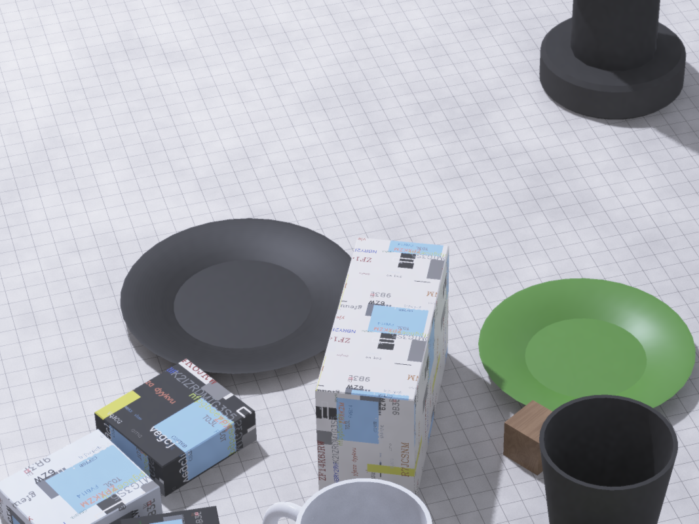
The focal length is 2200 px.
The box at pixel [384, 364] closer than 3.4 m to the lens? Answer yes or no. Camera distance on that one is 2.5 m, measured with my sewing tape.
Yes
